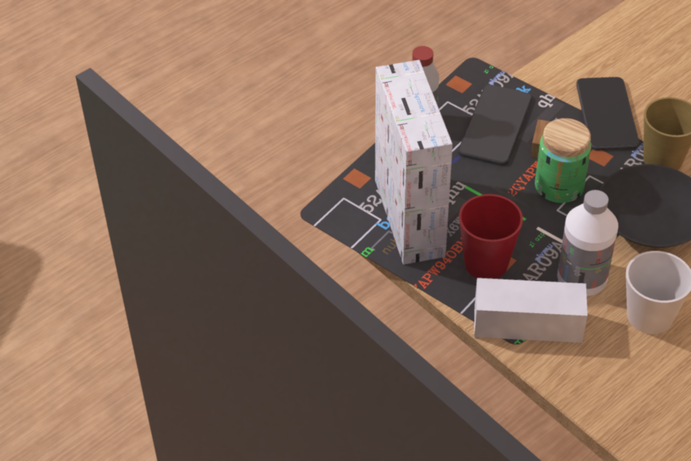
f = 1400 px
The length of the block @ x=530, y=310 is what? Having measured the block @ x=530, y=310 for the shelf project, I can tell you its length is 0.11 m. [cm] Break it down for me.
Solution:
True size ≈ 11.0 cm (from the question)
So the length is 11.0 cm.
